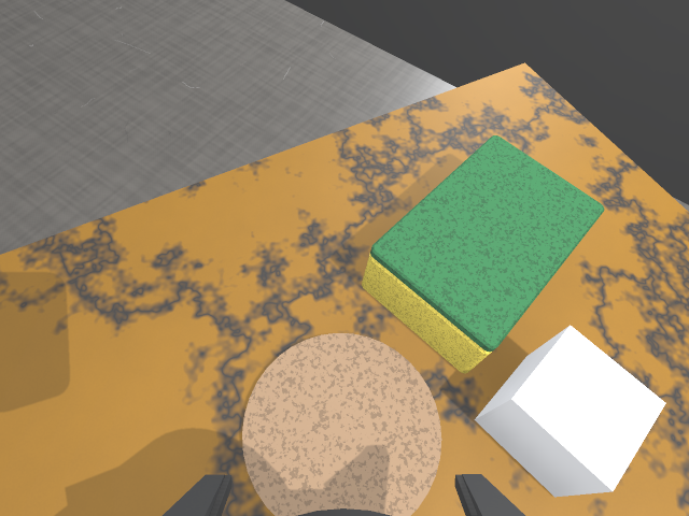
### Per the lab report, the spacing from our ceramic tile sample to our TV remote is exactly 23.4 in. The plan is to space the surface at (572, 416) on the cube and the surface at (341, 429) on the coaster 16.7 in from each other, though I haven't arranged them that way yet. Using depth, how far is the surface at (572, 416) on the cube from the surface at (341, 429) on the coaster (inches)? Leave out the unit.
3.7

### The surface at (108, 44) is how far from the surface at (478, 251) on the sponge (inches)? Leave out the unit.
11.5

